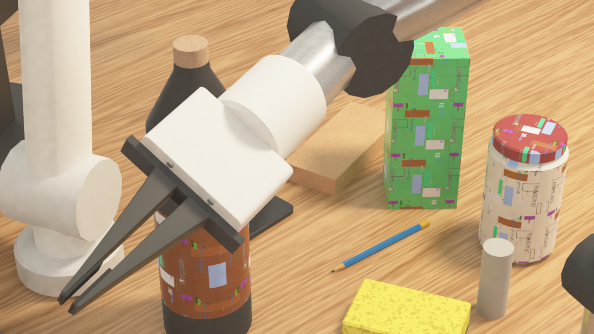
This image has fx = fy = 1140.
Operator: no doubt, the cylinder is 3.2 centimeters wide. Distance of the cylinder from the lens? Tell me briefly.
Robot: That's 121 centimeters.
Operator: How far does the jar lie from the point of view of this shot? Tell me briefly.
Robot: The depth is 125.3 centimeters.
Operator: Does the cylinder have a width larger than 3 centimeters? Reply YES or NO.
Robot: YES.
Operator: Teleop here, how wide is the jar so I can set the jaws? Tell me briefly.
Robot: 8.7 centimeters
